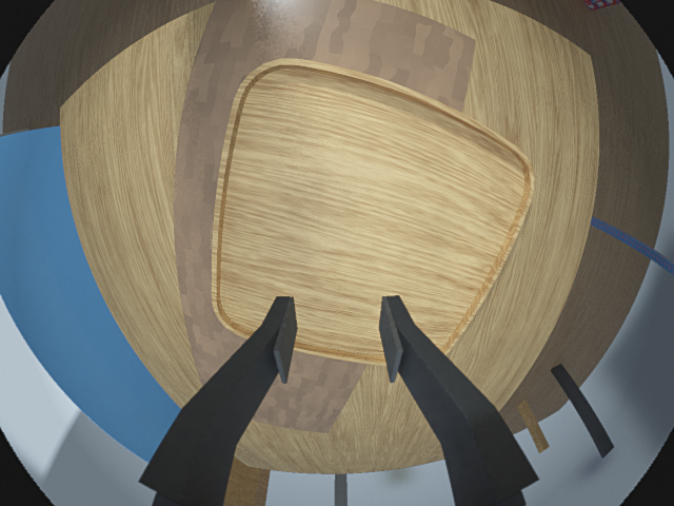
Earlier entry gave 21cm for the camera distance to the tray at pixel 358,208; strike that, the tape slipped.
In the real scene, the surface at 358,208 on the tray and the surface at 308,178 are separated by 5cm, point to point.
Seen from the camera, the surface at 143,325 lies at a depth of 25cm.
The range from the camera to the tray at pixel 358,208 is 18cm.
